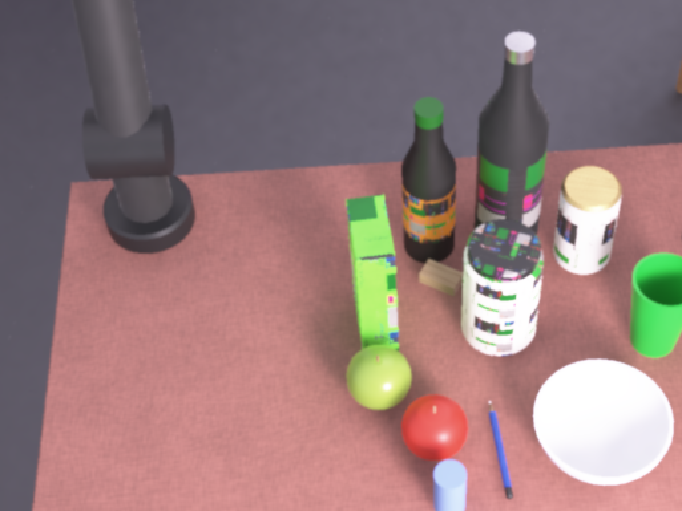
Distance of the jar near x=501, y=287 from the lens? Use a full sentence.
The camera sees the jar near x=501, y=287 at a depth of 1.28 meters.

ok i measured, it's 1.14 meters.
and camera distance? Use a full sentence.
The camera sees the jar near x=501, y=287 at a depth of 1.14 meters.

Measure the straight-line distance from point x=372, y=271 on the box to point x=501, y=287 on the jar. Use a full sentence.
The Euclidean distance from point x=372, y=271 on the box to point x=501, y=287 on the jar measures 0.12 meters.

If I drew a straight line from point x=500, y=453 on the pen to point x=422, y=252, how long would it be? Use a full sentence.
Going straight from point x=500, y=453 on the pen to point x=422, y=252 covers 0.24 meters.

